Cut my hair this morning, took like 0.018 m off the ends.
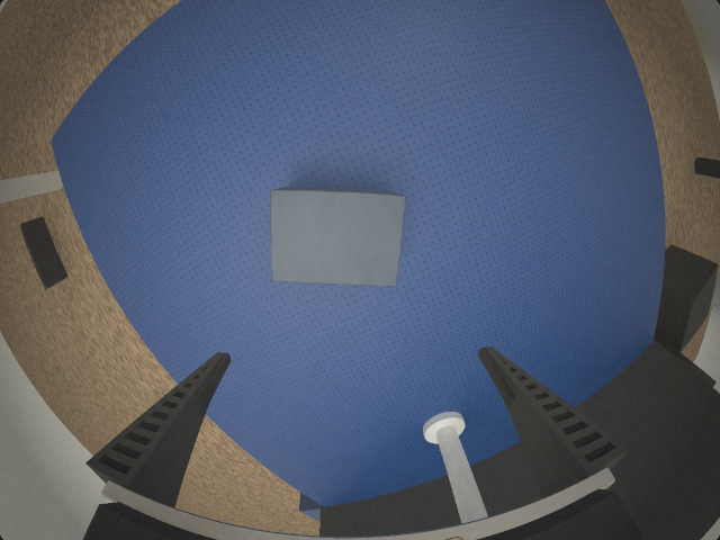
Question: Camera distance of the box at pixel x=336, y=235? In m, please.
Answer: 0.276

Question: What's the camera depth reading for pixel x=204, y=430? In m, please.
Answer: 1.537

